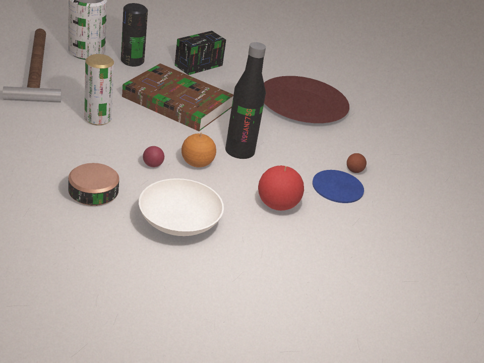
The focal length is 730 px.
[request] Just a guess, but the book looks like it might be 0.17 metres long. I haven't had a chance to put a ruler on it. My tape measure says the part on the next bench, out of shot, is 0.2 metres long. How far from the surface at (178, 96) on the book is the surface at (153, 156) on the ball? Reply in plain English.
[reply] The vector from the surface at (153, 156) on the ball to the surface at (178, 96) on the book has a length of 0.23 metres.
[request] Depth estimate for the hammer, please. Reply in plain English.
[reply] The camera sees the hammer at a depth of 1.5 metres.
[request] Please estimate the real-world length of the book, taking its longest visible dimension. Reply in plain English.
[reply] The overall length of the book works out to 0.2 metres.
